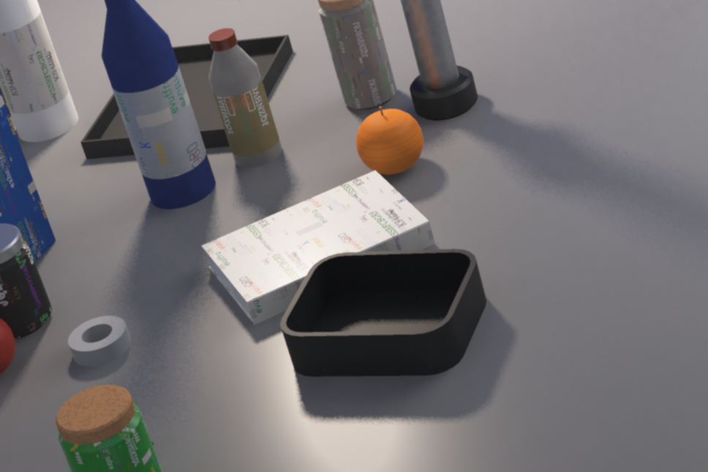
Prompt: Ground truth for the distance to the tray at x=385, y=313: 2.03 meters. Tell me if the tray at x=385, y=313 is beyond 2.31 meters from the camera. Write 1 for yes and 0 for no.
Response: 0

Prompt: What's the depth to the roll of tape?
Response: 2.07 meters

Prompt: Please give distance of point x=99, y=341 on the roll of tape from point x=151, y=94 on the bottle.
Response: 0.31 meters

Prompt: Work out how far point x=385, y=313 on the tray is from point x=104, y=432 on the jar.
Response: 0.35 meters

